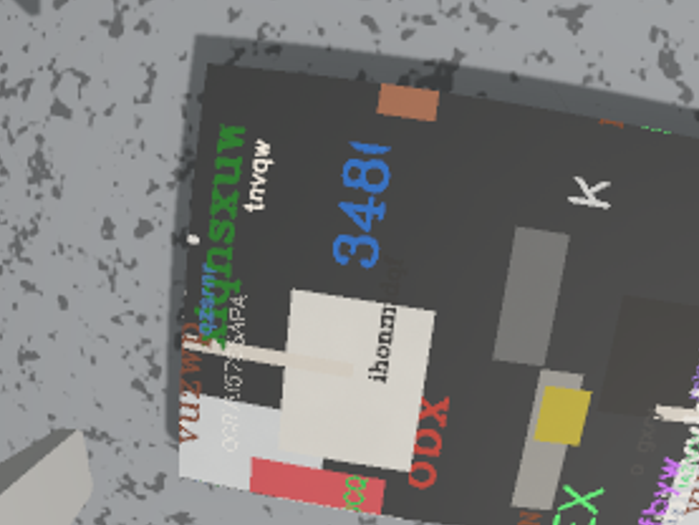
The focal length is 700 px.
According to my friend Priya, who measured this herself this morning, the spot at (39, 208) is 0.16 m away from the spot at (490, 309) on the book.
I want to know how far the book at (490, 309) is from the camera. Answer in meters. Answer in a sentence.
The camera sees the book at (490, 309) at a depth of 0.203 m.
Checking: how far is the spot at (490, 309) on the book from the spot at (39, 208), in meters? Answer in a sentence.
Between the spot at (490, 309) on the book and the spot at (39, 208), the distance is 0.16 m.
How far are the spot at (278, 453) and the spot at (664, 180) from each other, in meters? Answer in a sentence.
The spot at (278, 453) and the spot at (664, 180) are 0.148 m apart.
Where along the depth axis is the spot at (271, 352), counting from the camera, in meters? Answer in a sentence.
The distance from the camera to the spot at (271, 352) is 0.216 m.
